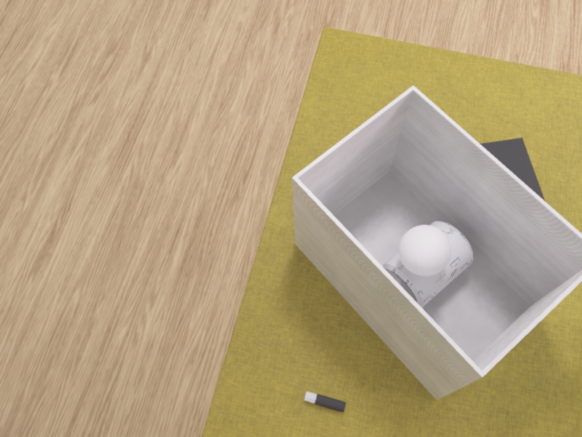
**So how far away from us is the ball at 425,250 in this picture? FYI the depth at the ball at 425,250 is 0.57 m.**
0.57 m

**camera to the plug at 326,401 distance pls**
~0.617 m

